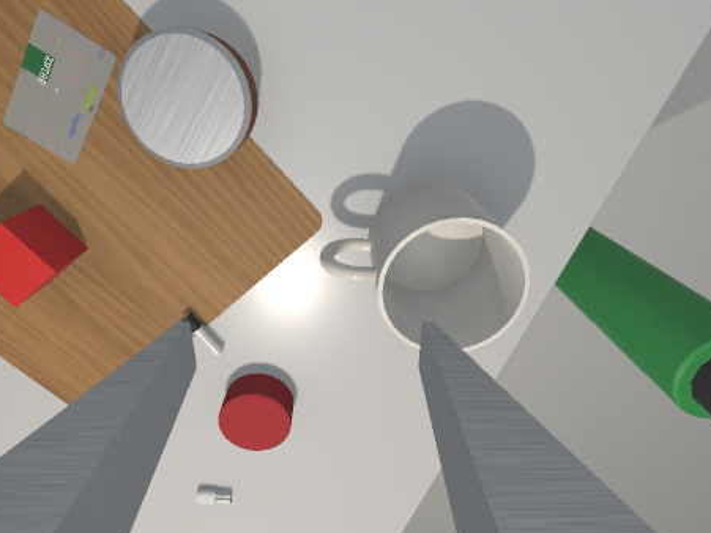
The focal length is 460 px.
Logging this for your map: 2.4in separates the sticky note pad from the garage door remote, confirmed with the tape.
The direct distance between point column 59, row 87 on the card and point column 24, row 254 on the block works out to 4.7in.
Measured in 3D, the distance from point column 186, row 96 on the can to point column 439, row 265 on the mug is 8.7in.
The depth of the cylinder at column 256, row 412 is 15.3in.
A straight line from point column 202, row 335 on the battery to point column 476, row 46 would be 11.9in long.
